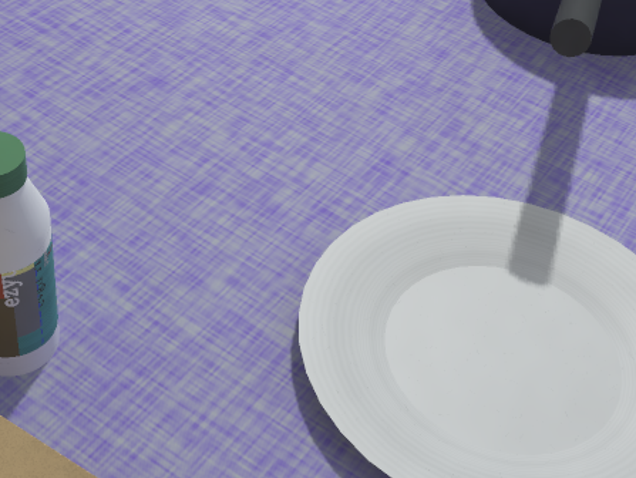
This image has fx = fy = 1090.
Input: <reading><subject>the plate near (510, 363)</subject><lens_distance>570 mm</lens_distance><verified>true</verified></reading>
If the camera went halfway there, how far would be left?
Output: That would be 285 mm.
